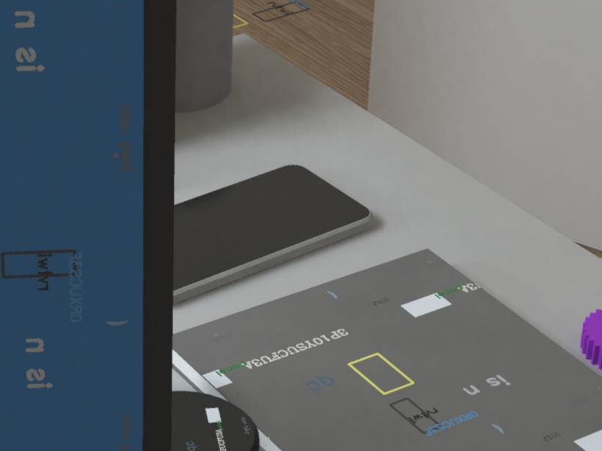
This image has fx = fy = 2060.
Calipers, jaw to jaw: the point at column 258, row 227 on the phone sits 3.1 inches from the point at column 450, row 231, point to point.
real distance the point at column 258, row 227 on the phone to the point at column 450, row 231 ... 3.1 inches.
